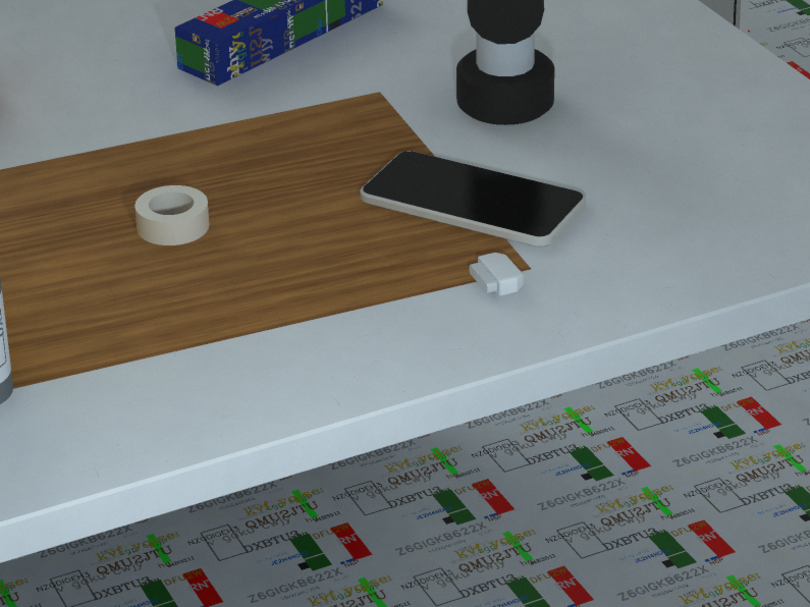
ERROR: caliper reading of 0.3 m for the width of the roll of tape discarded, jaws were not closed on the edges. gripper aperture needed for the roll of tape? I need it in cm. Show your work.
Distance ≈ 174.4 cm
Edges: (136, 215), (208, 215)
Span in the image = 208 - 136 = 72 px
Focal length ≈ 2500 px
Physical span = distance × span in the image / focal length = 174.4 × 72 / 2500 = 5.0 cm
